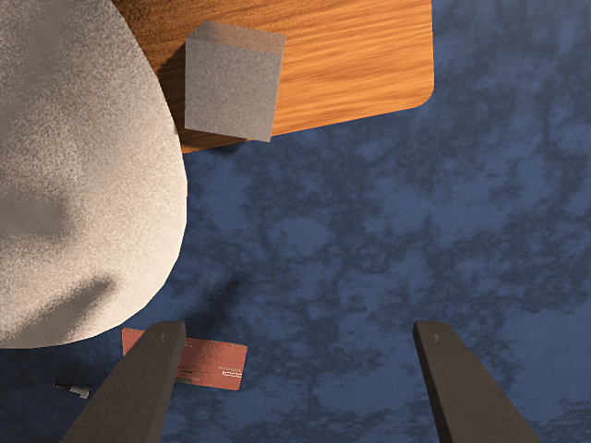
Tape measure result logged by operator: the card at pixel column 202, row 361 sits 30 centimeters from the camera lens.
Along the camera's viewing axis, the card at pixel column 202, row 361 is 30 centimeters out.
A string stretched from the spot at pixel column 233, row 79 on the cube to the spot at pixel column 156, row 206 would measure 8 centimeters.
